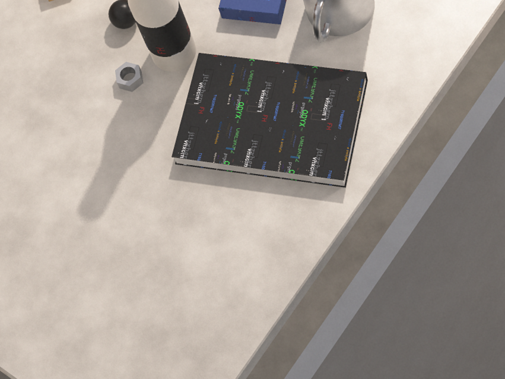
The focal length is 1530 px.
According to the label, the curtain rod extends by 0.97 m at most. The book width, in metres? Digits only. 0.15
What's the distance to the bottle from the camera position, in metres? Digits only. 1.88
